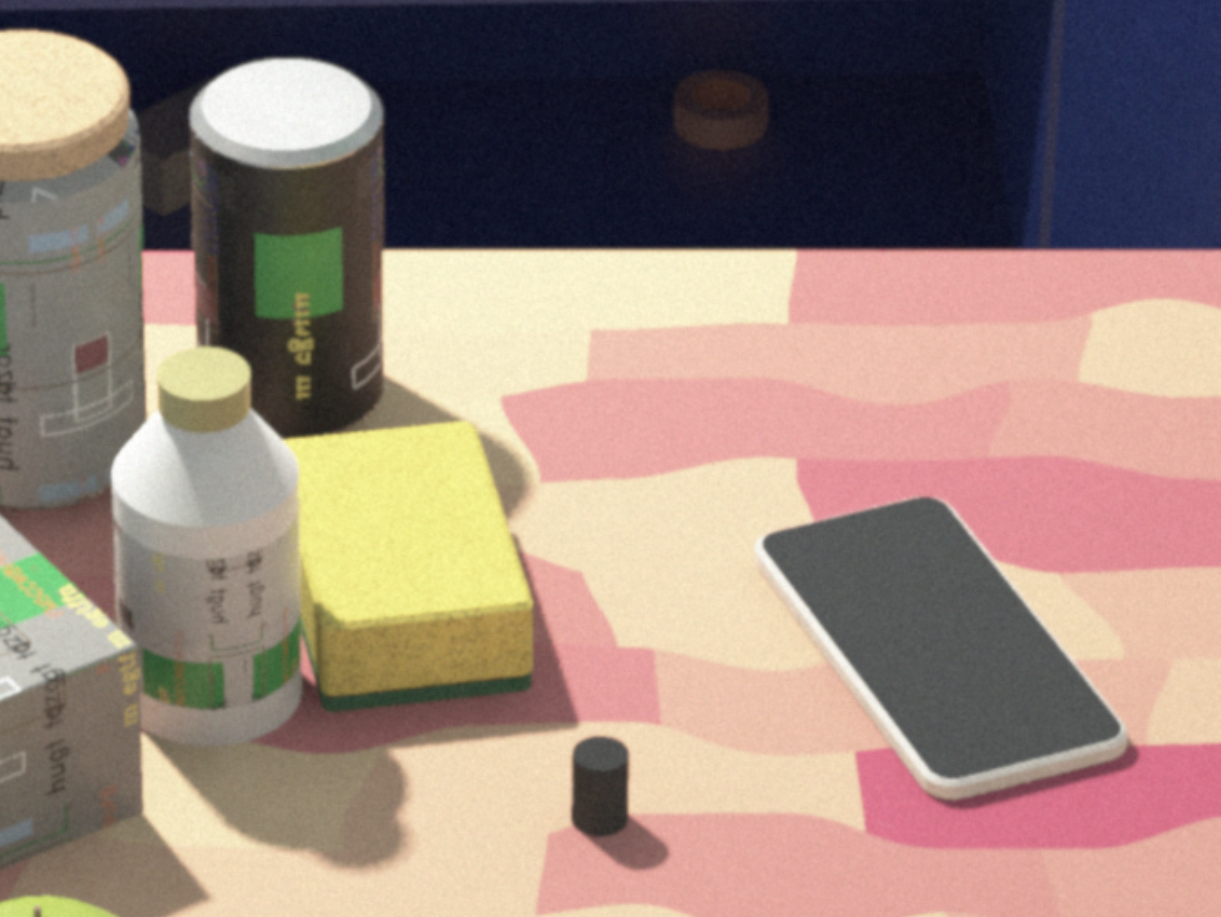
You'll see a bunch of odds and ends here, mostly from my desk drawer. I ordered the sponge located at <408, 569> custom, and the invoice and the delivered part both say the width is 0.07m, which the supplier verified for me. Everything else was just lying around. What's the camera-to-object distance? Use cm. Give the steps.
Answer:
Physical size = 7.0 cm (as stated)
Endpoints: (301, 577), (517, 554)
Size in pixels = √((517 - 301)² + (577 - 554)²) = 217 px
Focal length ≈ 6770 px
Distance from the camera = focal length × physical size / size in pixels = 6770 × 7.0 / 217 = 218.4 cm
